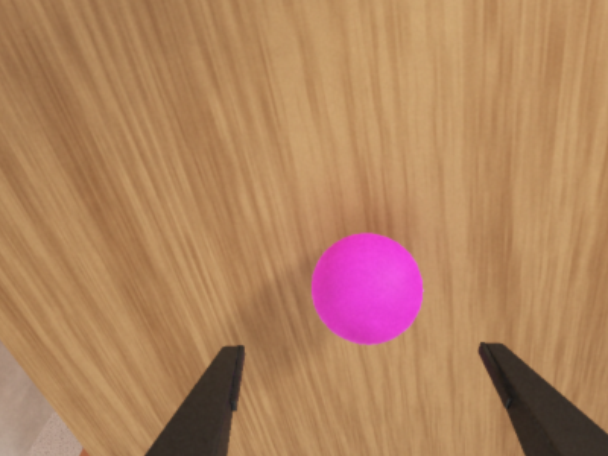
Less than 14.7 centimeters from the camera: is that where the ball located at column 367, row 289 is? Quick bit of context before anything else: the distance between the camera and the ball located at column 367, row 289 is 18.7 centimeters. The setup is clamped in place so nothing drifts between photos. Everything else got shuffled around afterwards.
No

